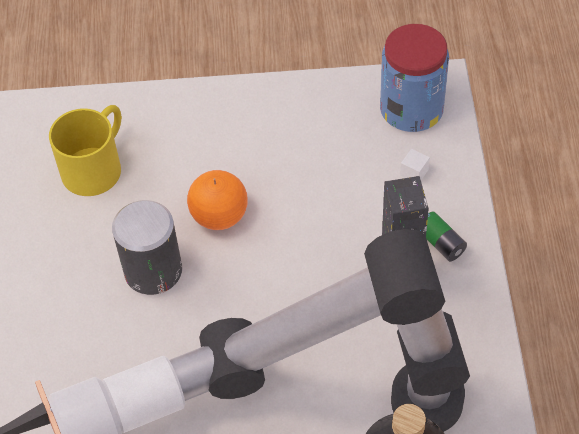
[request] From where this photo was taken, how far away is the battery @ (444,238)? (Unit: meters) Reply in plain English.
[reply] The battery @ (444,238) has a depth from the camera of 1.6 meters.
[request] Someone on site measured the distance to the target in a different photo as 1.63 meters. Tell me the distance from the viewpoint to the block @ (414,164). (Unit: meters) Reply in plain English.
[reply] The z-distance from the camera to the block @ (414,164) is 1.67 meters.
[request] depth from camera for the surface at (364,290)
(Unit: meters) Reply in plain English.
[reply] The distance from the camera to the surface at (364,290) is 1.26 meters.
